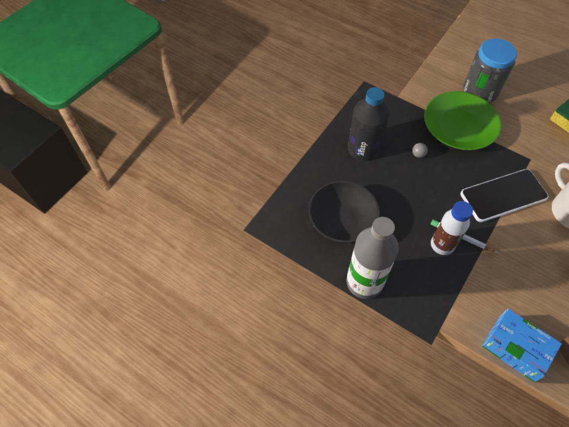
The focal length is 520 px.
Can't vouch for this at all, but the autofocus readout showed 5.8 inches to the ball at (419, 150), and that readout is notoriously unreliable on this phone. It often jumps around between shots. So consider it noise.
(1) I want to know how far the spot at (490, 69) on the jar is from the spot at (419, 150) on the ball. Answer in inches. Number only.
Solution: 8.2
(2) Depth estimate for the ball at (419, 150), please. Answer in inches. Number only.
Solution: 38.4
